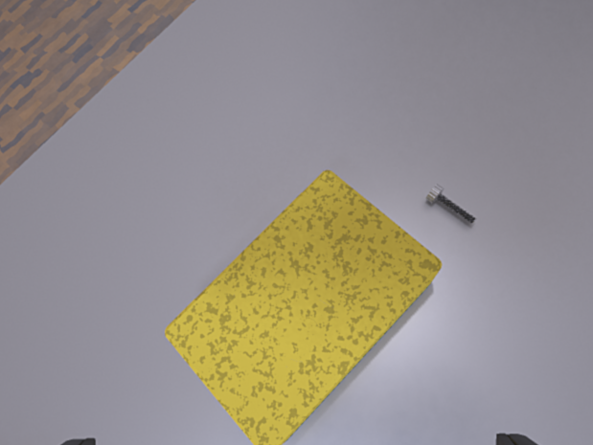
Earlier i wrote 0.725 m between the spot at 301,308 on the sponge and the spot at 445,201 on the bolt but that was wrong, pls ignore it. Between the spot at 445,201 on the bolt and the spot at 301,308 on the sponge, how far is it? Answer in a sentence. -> The Euclidean distance from the spot at 301,308 on the sponge to the spot at 445,201 on the bolt measures 0.094 m.
